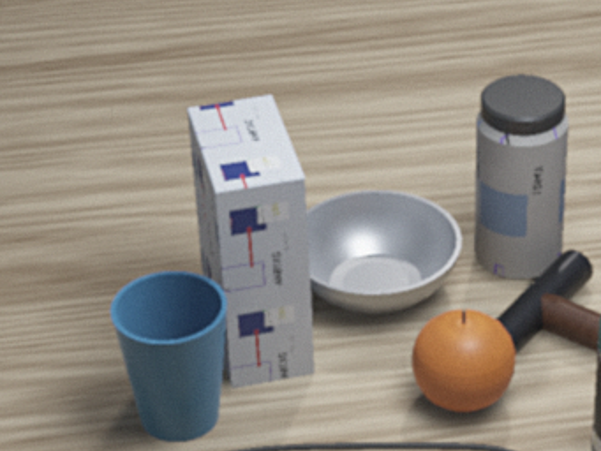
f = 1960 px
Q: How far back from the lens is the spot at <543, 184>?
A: roughly 1.33 m
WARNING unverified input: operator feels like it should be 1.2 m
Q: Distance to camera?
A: roughly 1.33 m
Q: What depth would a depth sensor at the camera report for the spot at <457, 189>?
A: roughly 1.47 m
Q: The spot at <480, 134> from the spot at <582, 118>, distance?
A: roughly 0.24 m
